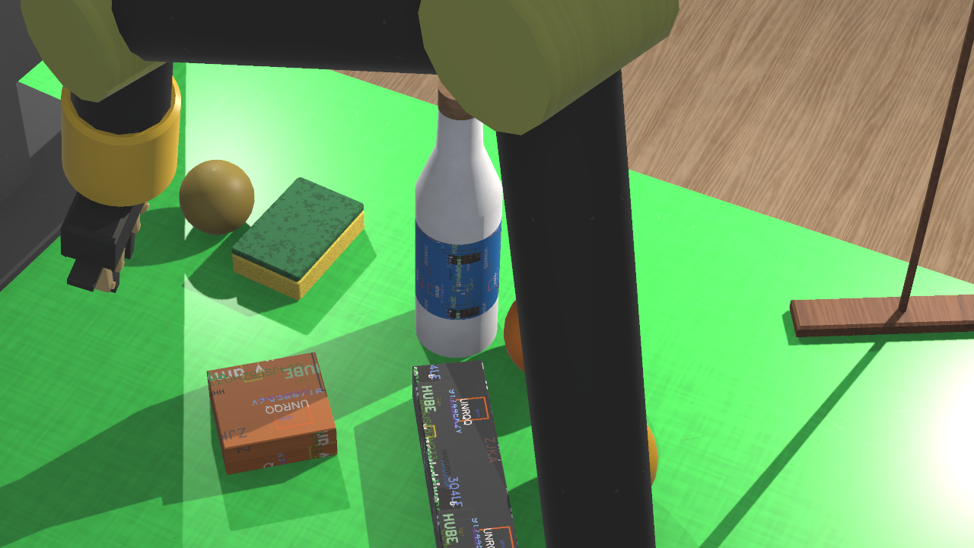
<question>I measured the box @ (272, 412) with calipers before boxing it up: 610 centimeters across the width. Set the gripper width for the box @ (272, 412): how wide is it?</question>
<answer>I think there's been a mix-up: it looks like 8 centimeters, not 610 centimeters.</answer>
